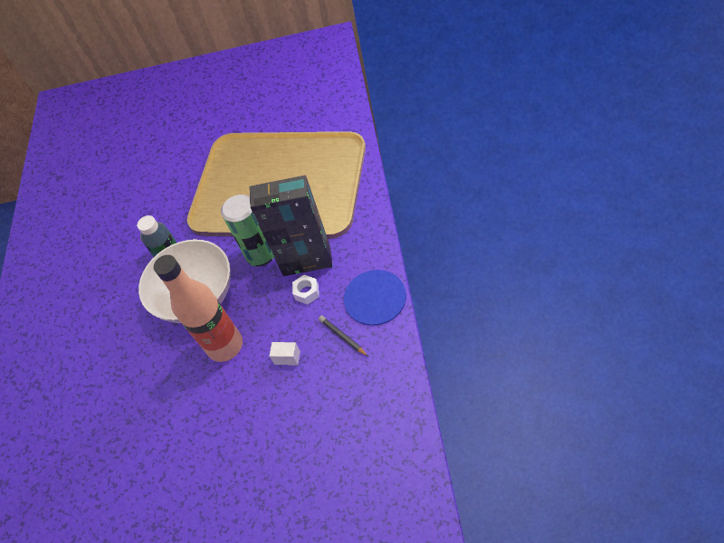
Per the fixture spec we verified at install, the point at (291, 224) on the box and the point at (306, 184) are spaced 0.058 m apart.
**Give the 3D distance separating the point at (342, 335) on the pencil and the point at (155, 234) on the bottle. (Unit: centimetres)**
Approx. 29.1 centimeters.

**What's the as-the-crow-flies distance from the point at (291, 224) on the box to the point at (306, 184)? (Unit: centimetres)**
5.8 centimeters.

